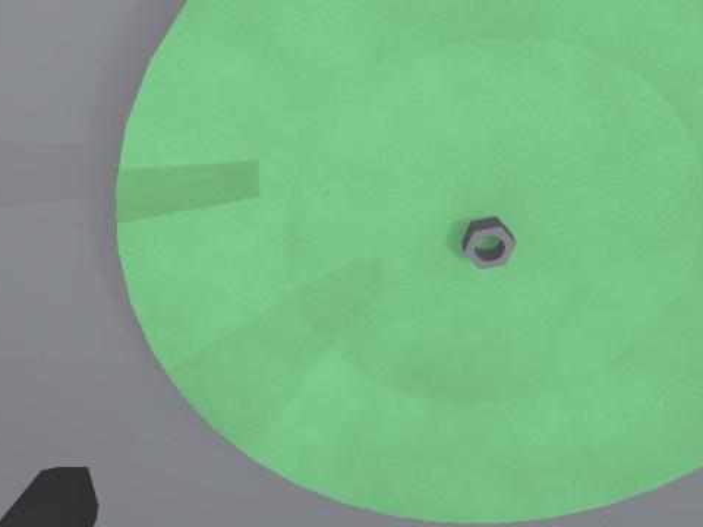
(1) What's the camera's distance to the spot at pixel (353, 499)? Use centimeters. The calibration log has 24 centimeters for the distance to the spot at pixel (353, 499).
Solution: 24 centimeters
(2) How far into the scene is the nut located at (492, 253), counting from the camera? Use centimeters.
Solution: 19.9 centimeters
